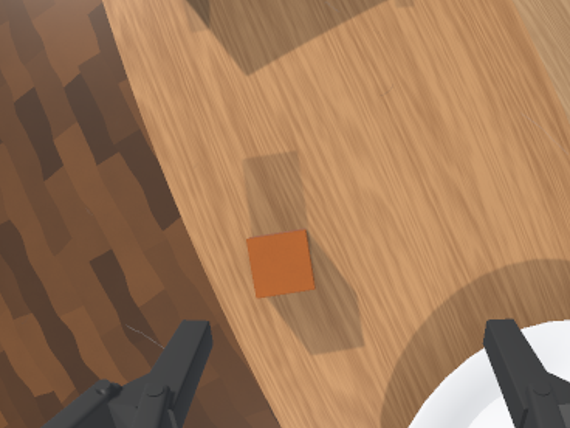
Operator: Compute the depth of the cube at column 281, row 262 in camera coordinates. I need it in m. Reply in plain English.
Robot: I'd say 0.22m.
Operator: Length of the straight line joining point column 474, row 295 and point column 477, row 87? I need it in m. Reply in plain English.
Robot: I'd say 0.11m.
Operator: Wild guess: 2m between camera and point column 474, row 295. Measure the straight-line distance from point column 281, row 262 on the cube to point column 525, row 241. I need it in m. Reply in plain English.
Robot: Roughly 0.13m.
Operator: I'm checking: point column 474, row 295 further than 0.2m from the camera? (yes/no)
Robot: yes
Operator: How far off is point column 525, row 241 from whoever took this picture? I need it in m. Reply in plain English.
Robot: Looks like 0.24m.
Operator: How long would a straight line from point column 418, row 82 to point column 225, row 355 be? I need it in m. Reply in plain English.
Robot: Roughly 0.17m.
